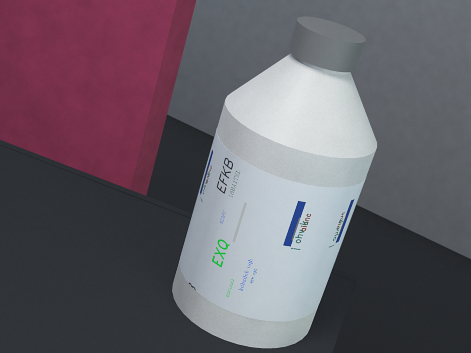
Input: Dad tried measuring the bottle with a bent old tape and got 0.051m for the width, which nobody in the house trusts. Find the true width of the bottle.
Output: About 0.068m.
